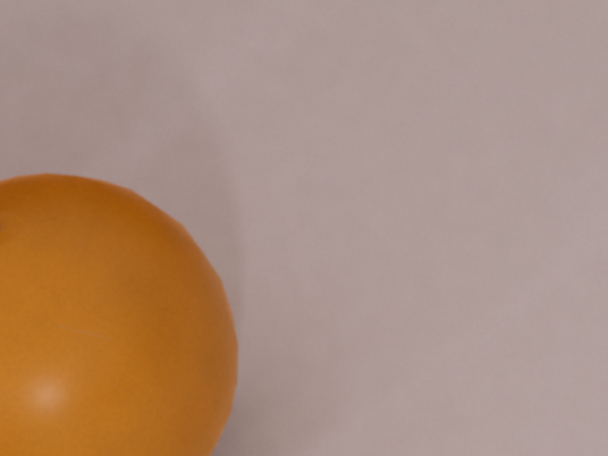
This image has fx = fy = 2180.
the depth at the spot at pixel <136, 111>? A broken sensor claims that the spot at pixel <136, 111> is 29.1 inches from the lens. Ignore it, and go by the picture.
About 22.7 inches
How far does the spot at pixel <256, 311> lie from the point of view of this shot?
About 19.9 inches
